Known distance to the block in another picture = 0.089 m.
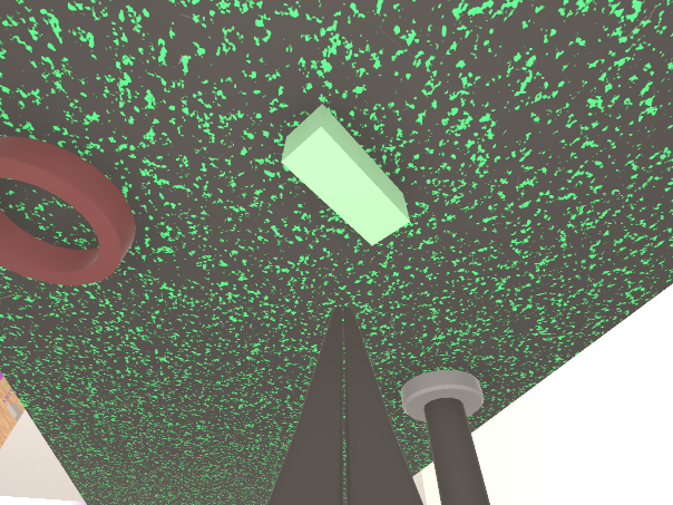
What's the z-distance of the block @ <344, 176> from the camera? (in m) Approx. 0.198 m.
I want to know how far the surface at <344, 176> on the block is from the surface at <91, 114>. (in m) Approx. 0.147 m.
